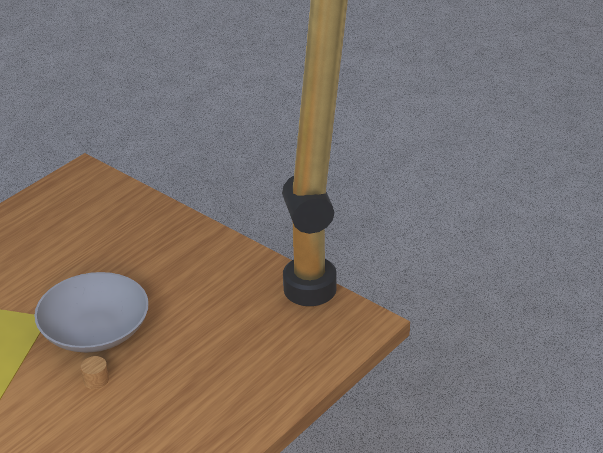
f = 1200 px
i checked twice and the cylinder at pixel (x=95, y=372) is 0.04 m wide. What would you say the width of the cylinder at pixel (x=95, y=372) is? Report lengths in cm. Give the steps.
True size ≈ 4.0 cm (as stated)
Answer: 4.0 cm
